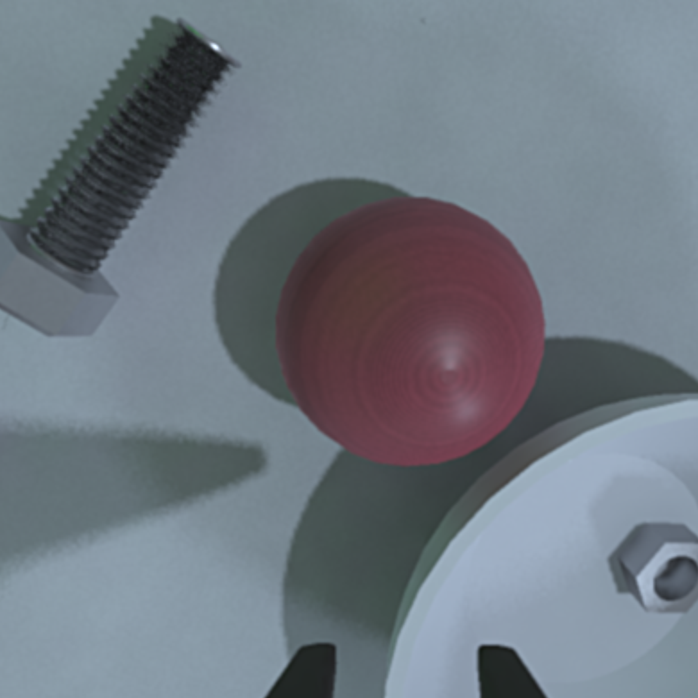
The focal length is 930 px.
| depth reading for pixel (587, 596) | 19.5 centimetres |
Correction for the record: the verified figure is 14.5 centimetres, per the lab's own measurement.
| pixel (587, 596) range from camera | 14.5 centimetres |
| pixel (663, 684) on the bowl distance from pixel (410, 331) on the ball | 9 centimetres |
